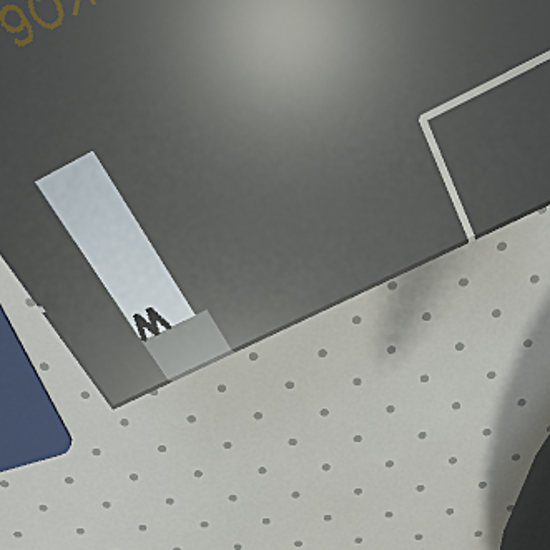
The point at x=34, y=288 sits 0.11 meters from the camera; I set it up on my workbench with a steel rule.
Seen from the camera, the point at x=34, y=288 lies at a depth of 0.11 meters.
